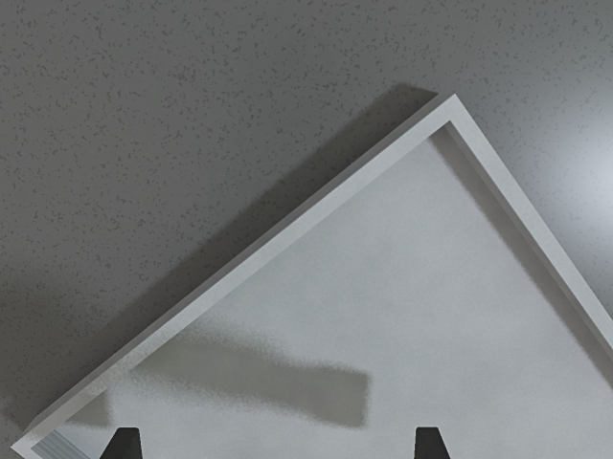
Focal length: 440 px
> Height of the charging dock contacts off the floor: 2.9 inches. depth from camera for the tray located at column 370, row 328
5.9 inches
